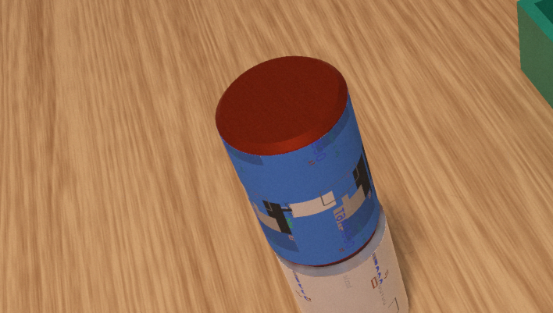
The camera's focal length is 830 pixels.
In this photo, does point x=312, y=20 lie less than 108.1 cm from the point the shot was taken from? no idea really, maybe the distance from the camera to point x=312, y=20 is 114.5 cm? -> yes
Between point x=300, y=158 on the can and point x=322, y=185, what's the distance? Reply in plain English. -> The vector from point x=300, y=158 on the can to point x=322, y=185 has a length of 2.6 cm.
